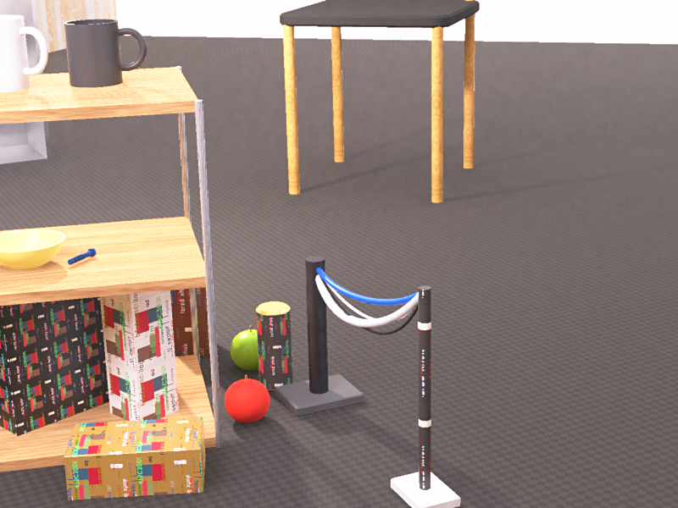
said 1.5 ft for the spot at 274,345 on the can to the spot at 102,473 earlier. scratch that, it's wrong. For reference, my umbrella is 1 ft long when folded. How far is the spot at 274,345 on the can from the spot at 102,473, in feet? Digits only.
1.3
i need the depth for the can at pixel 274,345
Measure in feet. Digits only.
5.9
